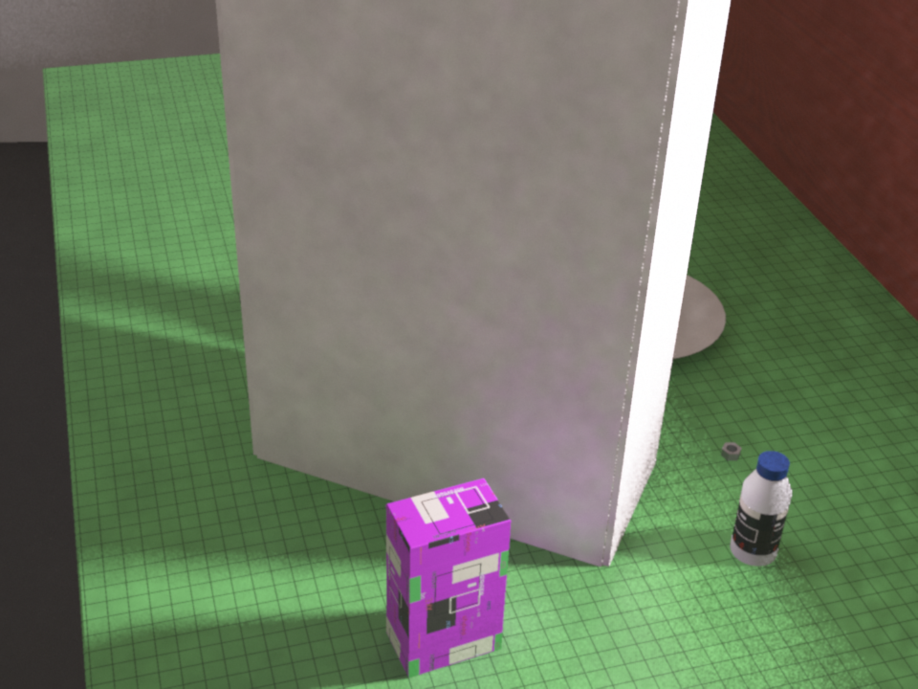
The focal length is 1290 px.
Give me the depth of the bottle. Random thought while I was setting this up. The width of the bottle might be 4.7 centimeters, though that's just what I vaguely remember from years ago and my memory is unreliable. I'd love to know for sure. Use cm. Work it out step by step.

Real size ≈ 4.6 cm
Endpoints: (739, 502), (786, 514)
Size in pixels = sqrt((786 - 739)^2 + (514 - 502)^2) = 49 px
Distance = focal length * real size / size in pixels = 1290 * 4.6 / 49 = 121.1 cm
